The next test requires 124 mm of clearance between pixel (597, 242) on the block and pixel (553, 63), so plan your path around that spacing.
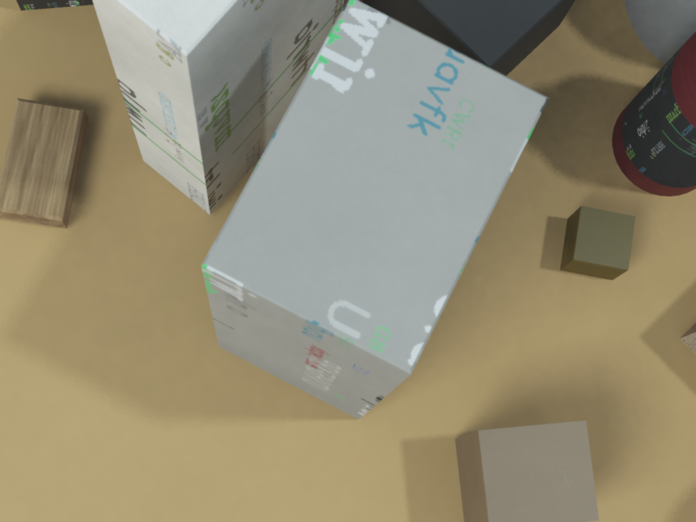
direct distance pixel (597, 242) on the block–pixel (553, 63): 90 mm.
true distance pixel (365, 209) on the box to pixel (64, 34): 241 mm.
